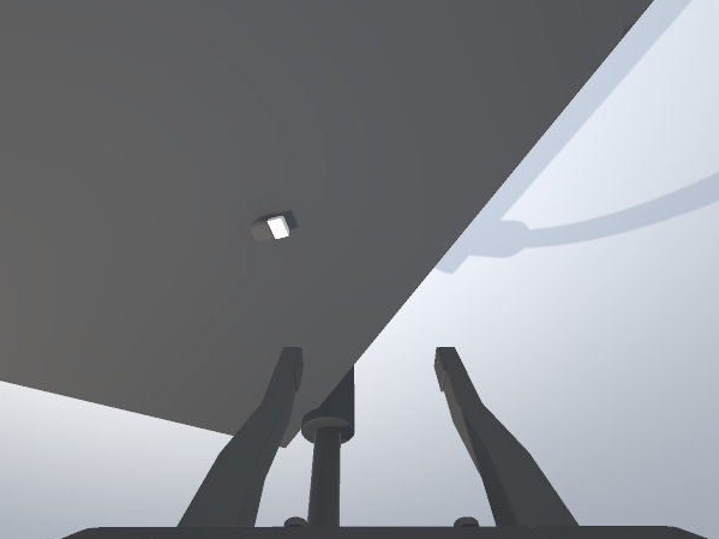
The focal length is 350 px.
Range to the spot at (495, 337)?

Close to 55.4 in.

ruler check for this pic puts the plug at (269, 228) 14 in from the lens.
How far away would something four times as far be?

It works out to 56 in.

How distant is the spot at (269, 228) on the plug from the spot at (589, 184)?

41 in

